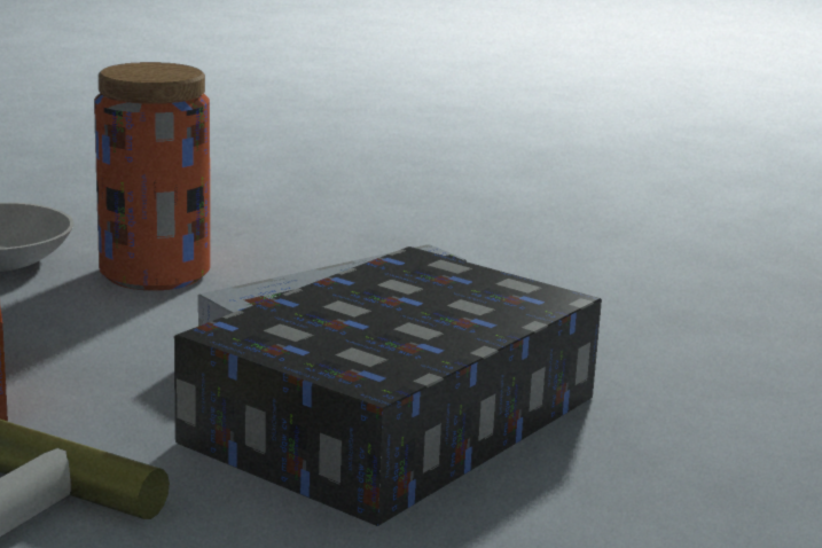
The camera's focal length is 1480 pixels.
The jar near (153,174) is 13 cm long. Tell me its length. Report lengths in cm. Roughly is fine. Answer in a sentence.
It's 13 cm long.

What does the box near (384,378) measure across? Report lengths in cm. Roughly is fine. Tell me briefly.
20 cm wide.

